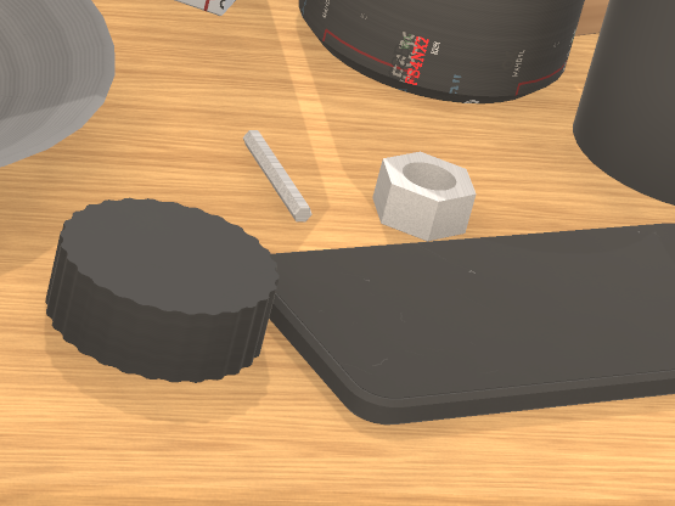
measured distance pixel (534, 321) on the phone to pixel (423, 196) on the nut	6 cm
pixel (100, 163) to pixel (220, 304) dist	11 cm
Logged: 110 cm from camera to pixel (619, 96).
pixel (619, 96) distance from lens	110 cm
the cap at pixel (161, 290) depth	94 cm
